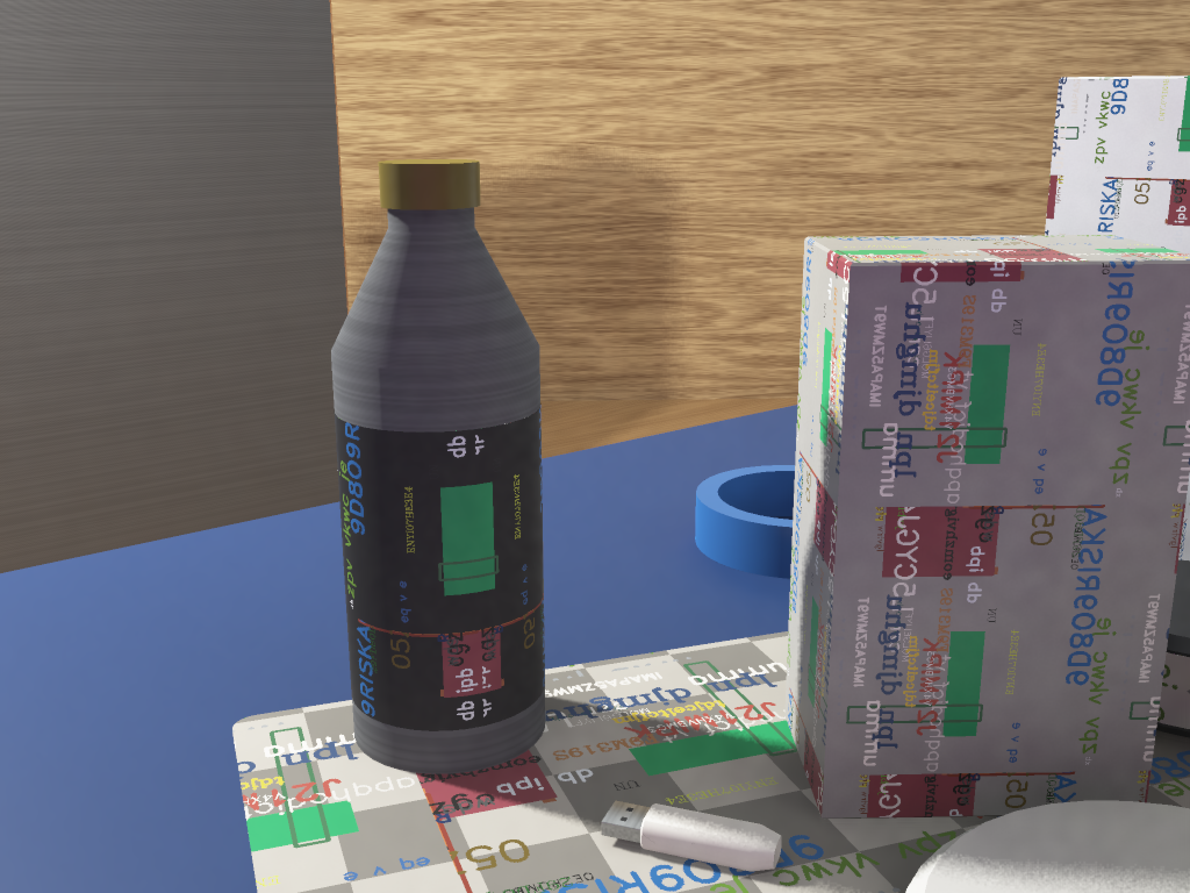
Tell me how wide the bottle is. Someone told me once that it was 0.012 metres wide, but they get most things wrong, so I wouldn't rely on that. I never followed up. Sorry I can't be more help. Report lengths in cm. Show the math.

Distance from the camera ≈ 38.5 cm
Endpoints: (338, 468), (540, 464)
Size in pixels = √((540 - 338)² + (468 - 464)²) = 202 px
Focal length ≈ 1250 px
Real size = distance from the camera · size in pixels / focal length = 38.5 · 202 / 1250 = 6.2 cm
